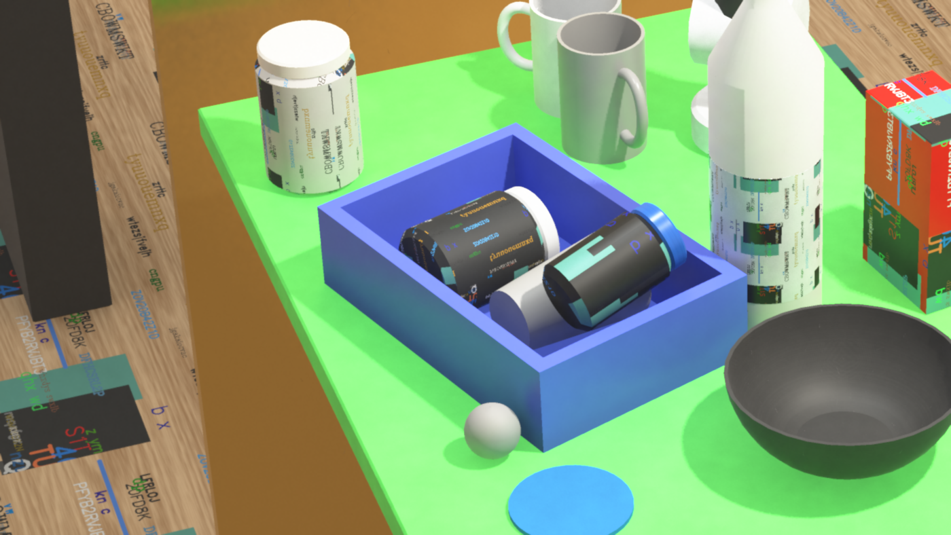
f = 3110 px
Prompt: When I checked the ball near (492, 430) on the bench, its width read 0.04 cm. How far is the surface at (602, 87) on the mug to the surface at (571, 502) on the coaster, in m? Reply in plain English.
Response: About 0.48 metres, straight-line.

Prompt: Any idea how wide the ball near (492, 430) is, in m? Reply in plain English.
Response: About 0.04 metres, going by the photo. Is 0.04 cm a typo?

